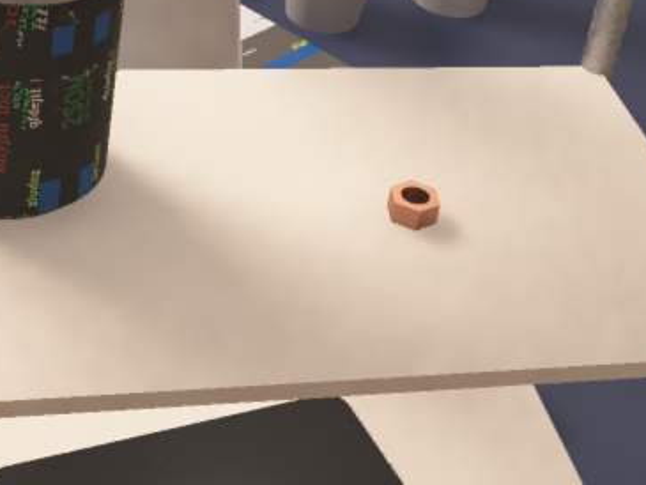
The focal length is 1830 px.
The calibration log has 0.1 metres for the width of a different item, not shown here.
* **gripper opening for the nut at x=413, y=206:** 0.018 metres
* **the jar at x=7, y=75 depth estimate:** 0.562 metres
